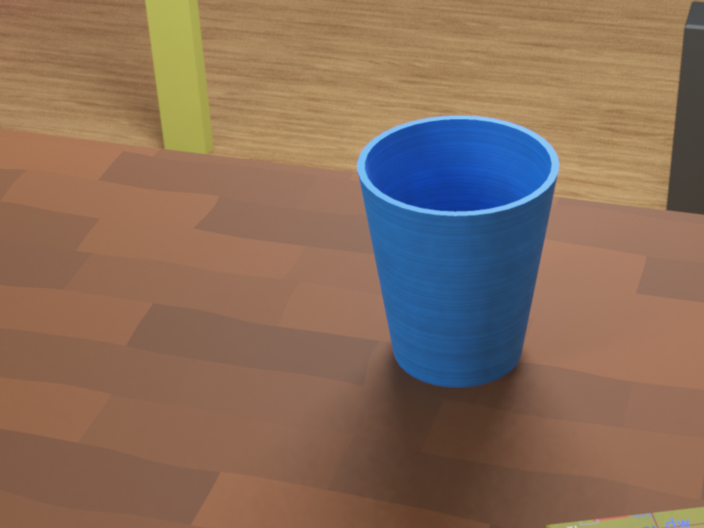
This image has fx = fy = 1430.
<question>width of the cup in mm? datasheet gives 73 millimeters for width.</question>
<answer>73 millimeters.</answer>
